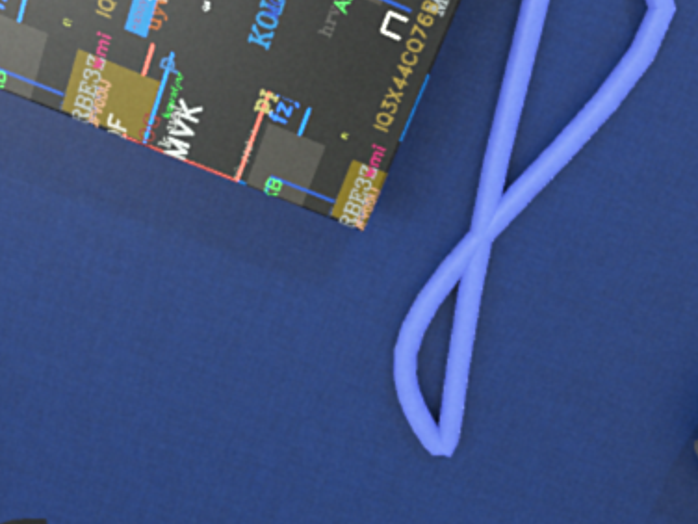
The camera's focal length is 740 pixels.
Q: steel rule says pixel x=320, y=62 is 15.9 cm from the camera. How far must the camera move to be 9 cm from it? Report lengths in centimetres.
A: 6.9 cm
